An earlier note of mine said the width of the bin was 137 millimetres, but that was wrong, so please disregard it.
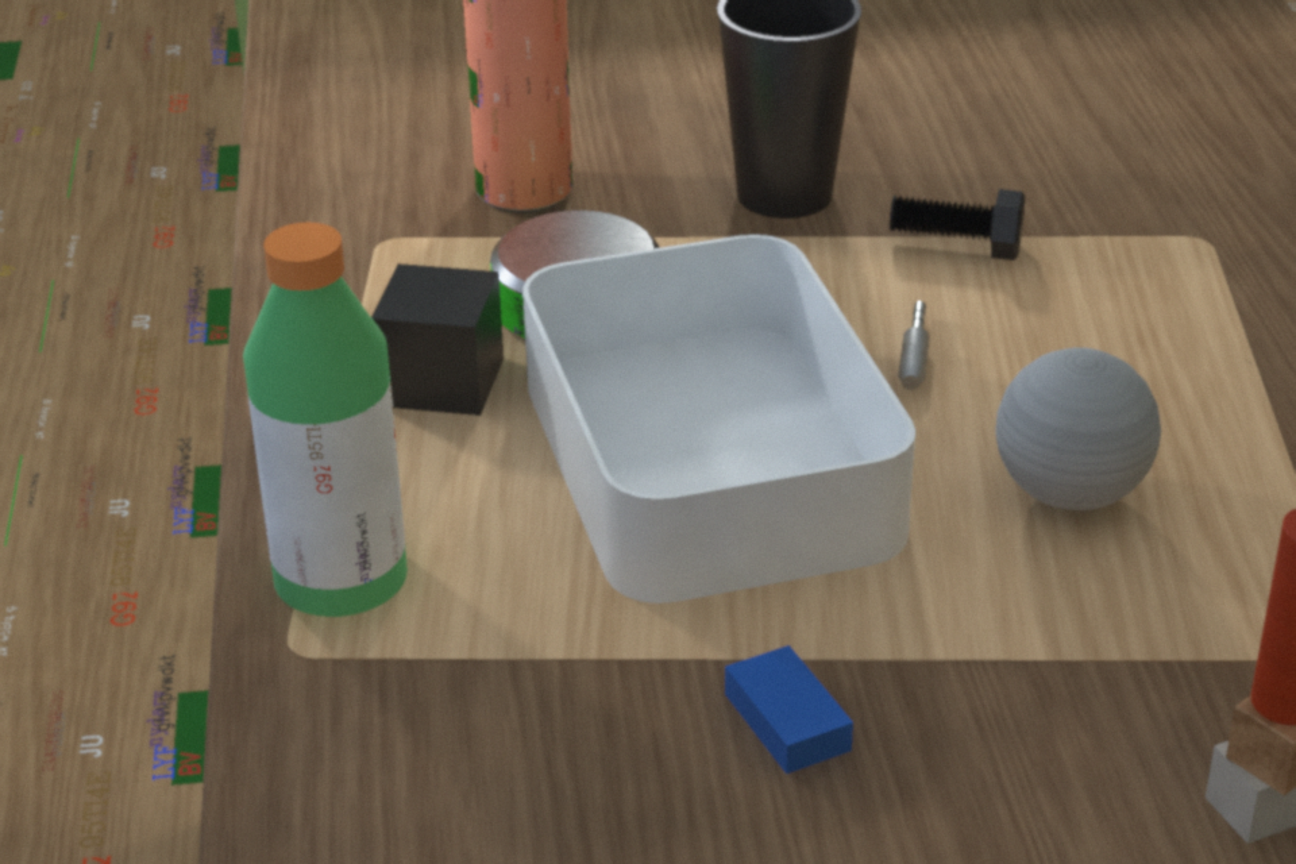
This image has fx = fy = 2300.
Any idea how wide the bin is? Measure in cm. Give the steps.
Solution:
Depth ≈ 102.6 cm
Edge pixels: (551, 445), (885, 382)
Size in the image = √((885 − 551)² + (445 − 382)²) = 340 px
Physical size = depth × size in the image ÷ focal length = 102.6 × 340 ÷ 2300 = 15.2 cm
